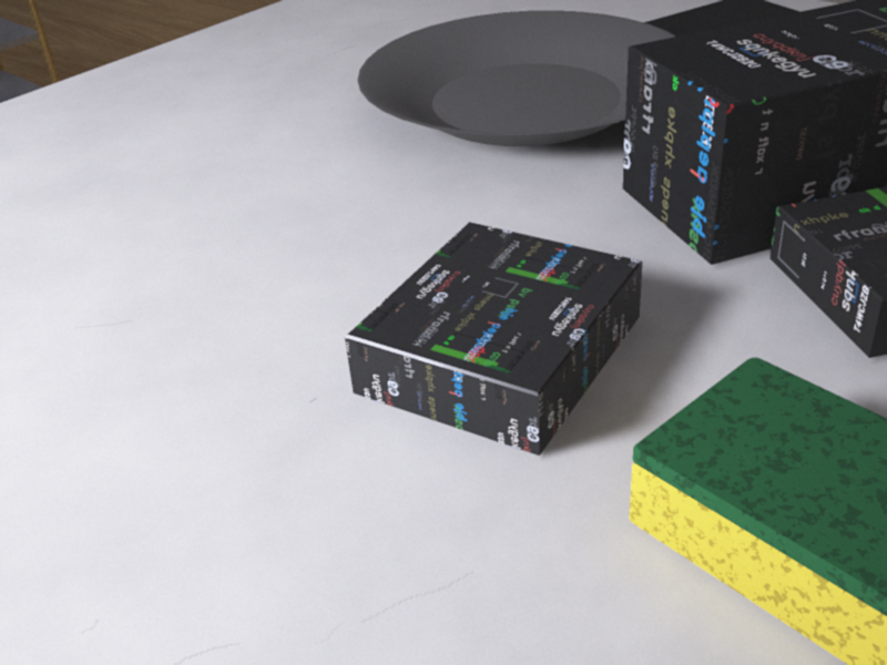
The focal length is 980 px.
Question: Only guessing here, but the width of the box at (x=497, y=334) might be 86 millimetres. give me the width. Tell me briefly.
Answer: My estimate is 83 millimetres.

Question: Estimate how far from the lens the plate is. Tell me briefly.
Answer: Roughly 601 millimetres from the viewpoint.

